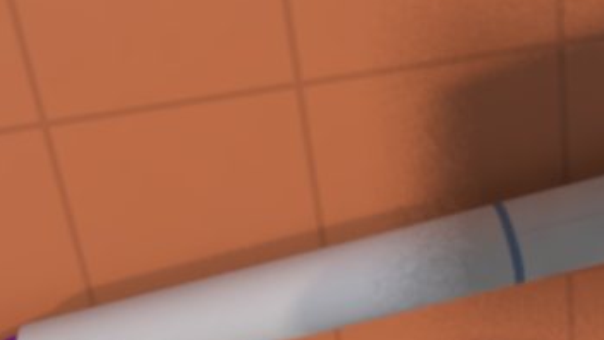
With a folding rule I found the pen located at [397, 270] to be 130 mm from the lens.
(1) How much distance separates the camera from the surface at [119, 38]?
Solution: 126 mm
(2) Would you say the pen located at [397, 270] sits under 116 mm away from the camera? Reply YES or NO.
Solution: NO
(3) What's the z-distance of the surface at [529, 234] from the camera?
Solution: 129 mm
